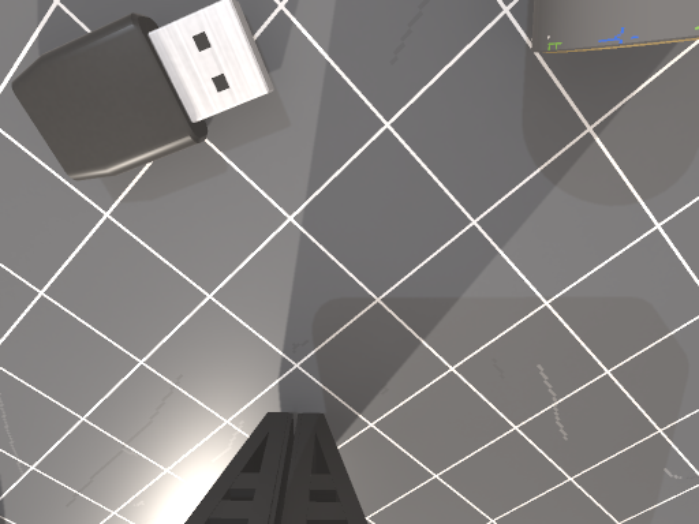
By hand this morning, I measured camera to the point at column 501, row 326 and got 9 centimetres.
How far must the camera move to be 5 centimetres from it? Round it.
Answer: 4 centimetres
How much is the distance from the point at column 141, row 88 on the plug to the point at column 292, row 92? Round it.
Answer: Roughly 2 centimetres
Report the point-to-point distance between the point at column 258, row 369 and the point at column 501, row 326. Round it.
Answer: Roughly 5 centimetres
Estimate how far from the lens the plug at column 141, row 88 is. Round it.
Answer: Roughly 6 centimetres
